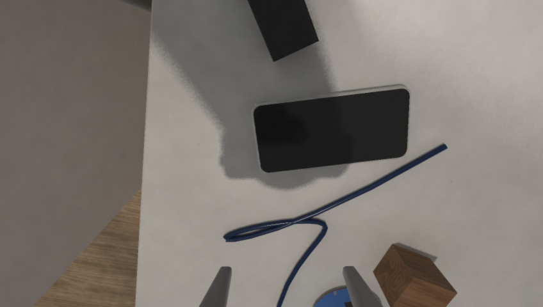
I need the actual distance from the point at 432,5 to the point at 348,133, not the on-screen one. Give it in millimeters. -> 125 millimetres
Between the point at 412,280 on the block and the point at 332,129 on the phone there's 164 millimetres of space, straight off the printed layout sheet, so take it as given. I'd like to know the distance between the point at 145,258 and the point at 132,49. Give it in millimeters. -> 735 millimetres
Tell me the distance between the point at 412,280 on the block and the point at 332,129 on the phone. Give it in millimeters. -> 164 millimetres
